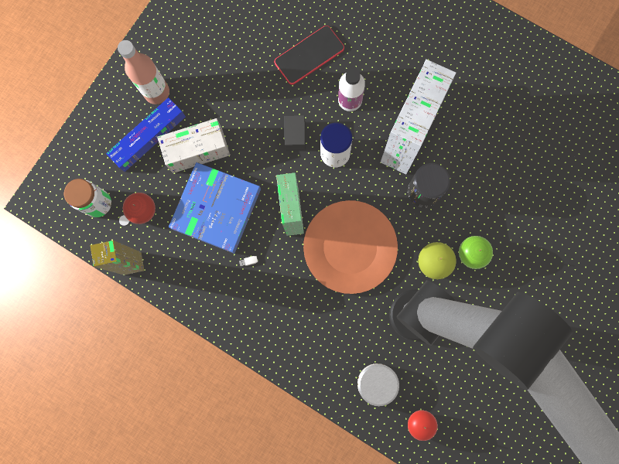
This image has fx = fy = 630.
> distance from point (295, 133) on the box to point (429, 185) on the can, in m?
0.31 metres
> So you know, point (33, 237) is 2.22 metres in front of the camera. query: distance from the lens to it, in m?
2.22 metres
